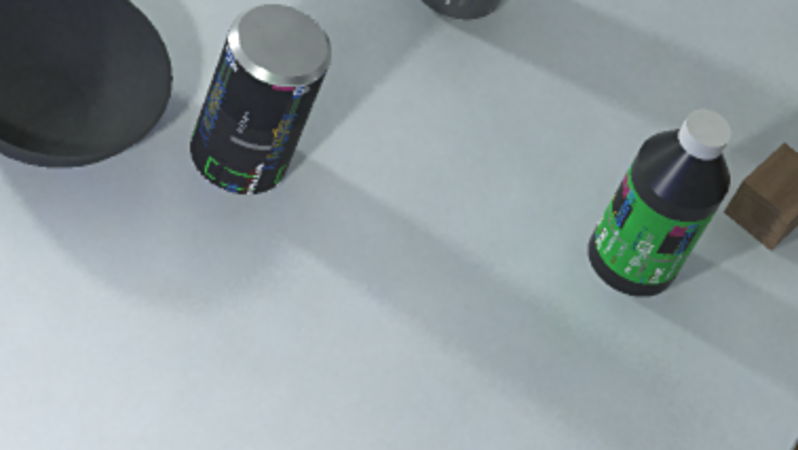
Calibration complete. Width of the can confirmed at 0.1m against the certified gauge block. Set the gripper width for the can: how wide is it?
0.1m.

